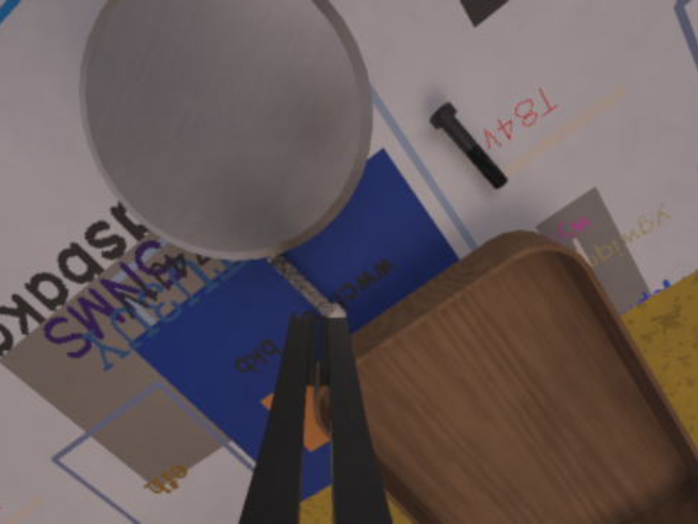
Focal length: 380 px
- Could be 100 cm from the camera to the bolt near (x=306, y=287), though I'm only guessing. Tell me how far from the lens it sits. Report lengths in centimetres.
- Approximately 15.5 cm.
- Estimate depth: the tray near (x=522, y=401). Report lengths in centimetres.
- Around 18.7 cm.
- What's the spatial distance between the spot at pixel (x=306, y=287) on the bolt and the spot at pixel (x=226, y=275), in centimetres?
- 3.5 cm
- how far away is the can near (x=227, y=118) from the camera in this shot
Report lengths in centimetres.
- Looks like 10.6 cm.
